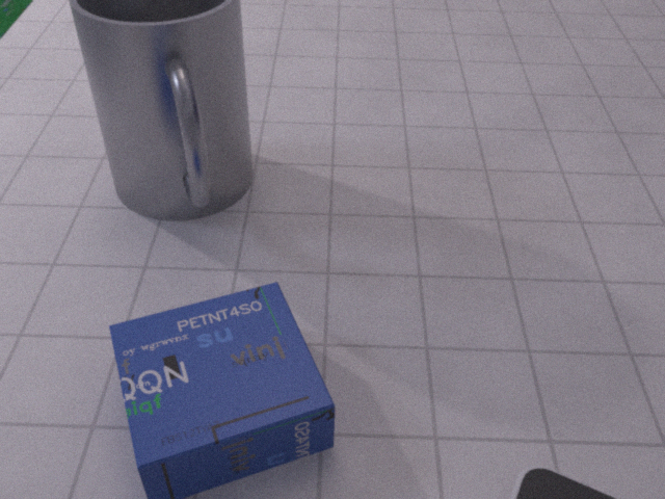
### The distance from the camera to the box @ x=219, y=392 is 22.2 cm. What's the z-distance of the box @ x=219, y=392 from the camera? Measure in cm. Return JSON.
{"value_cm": 22.2}

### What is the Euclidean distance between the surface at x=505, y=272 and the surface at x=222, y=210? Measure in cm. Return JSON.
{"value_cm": 13.7}

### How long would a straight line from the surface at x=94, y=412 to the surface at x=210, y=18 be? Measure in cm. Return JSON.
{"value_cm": 15.6}

